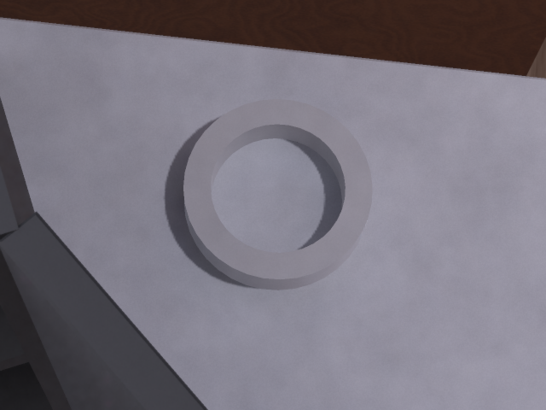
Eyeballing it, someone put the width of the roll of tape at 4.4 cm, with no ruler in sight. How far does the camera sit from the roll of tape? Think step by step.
Real span ~ 10.6 cm
Edge pixels: (185, 171), (368, 217)
Span in pixels = sqrt((368 - 185)**2 + (217 - 171)**2) = 189 px
Focal length ~ 1640 px
Distance = focal length * real span / span in pixels = 1640 * 10.6 / 189 = 92.0 cm
